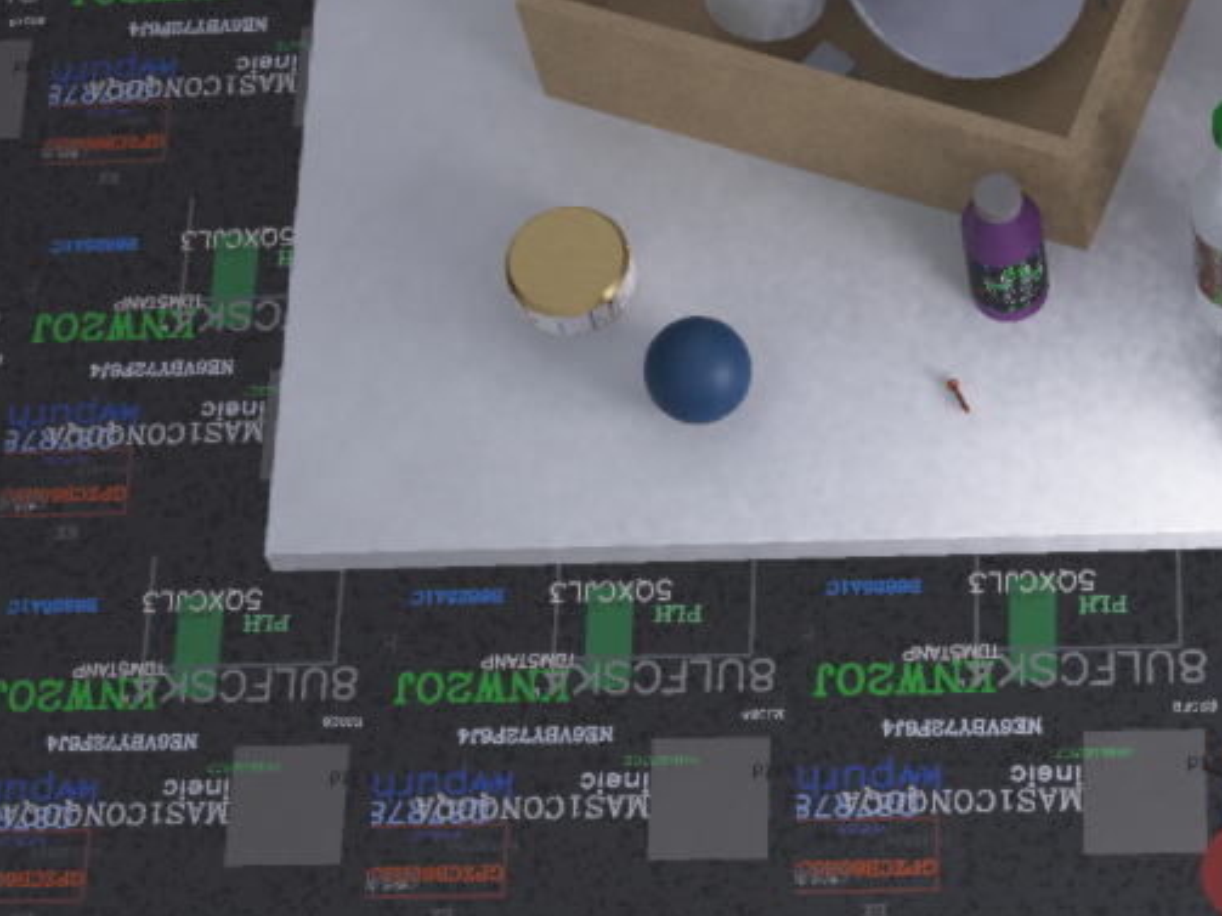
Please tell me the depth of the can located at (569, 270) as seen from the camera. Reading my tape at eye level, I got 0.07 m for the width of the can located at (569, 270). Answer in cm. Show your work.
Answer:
Physical size = 7.0 cm (as stated)
Edges: (510, 290), (628, 251)
Size in pixels = √((628 - 510)² + (290 - 251)²) = 124 px
Focal length ≈ 3920 px
Distance = focal length × physical size / size in pixels = 3920 × 7.0 / 124 = 221.3 cm
